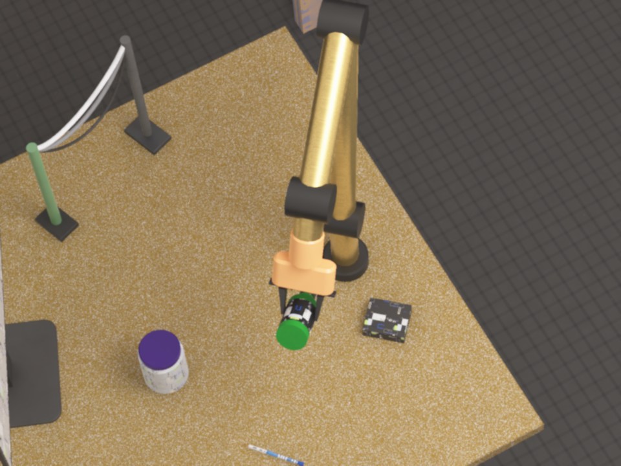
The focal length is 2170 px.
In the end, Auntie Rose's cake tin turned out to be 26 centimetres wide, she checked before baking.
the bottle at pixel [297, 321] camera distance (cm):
382
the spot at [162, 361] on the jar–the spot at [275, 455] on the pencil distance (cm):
28
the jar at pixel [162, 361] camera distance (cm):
409
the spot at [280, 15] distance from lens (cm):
563
